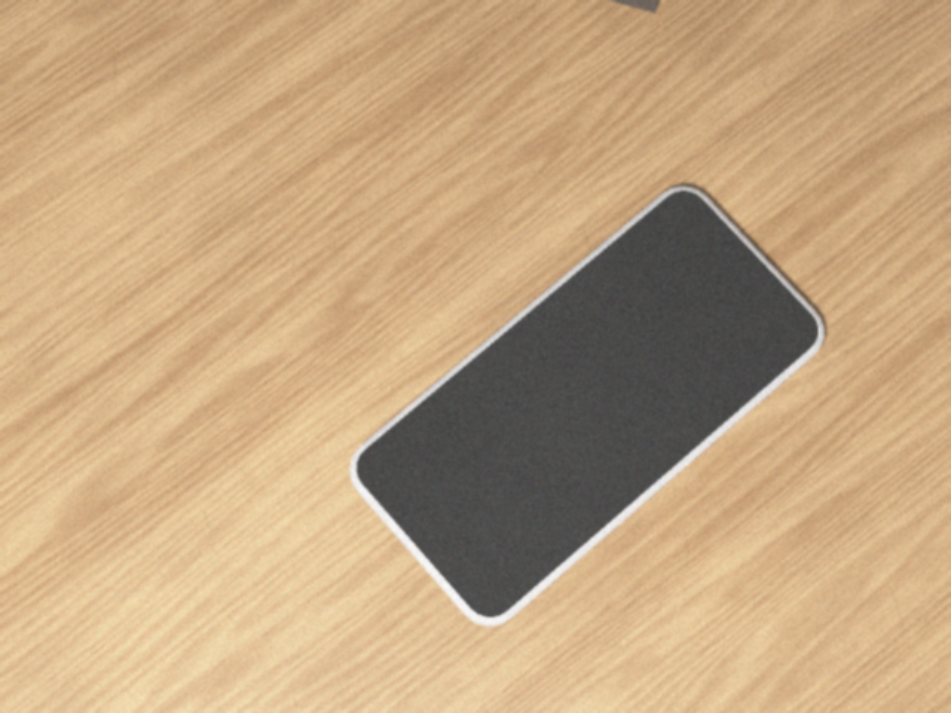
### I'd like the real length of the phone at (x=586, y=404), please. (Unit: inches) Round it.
6 inches

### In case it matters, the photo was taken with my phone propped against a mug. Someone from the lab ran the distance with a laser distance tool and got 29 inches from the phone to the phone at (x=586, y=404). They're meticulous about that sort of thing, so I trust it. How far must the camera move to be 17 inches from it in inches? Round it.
12 inches

